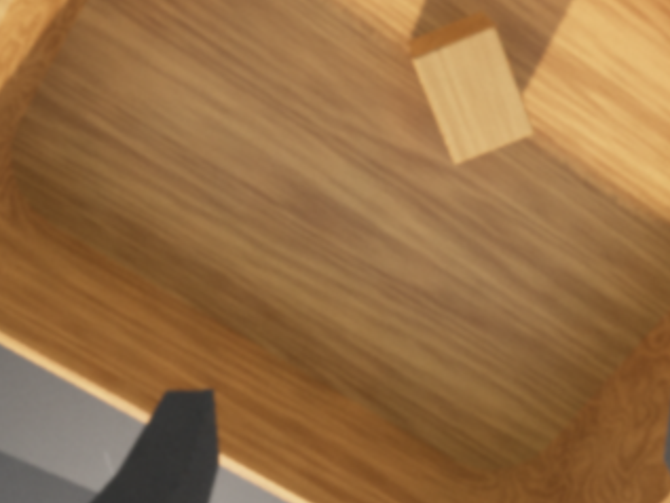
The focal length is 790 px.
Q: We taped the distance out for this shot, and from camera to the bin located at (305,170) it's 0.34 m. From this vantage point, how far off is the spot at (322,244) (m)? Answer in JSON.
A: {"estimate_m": 0.354}
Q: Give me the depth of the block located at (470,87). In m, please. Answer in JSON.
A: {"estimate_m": 0.28}
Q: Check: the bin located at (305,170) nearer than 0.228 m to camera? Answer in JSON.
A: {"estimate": false}
